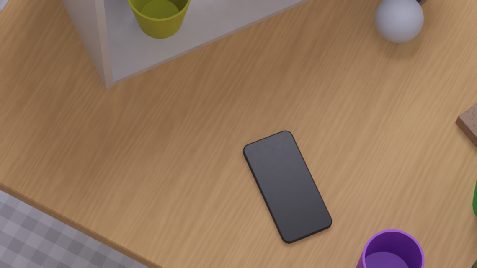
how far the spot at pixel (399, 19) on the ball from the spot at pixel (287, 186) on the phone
approx. 0.27 metres
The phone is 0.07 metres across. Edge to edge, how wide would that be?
0.07 metres
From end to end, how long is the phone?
approx. 0.15 metres
